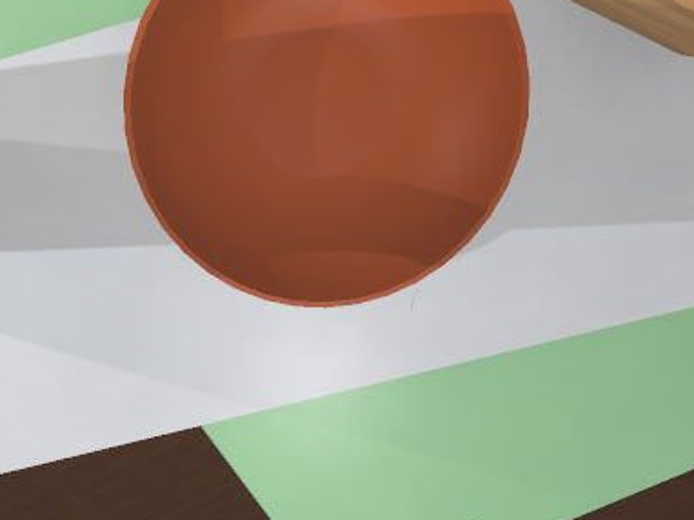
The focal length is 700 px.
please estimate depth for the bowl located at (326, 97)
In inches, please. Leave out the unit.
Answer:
13.6
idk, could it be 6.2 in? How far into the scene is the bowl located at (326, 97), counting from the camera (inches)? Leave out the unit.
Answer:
13.6
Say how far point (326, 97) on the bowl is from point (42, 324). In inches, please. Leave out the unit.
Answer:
7.7
